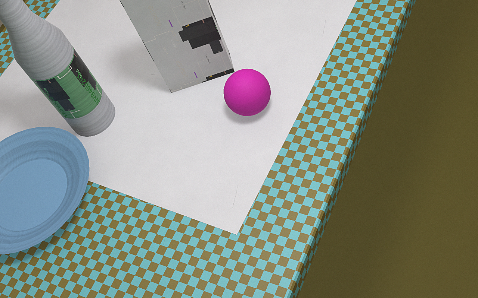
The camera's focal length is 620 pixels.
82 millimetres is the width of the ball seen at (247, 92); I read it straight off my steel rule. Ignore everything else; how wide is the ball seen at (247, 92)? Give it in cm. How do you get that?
Physical size ≈ 8.2 cm (given)
So the width is 8.2 cm.
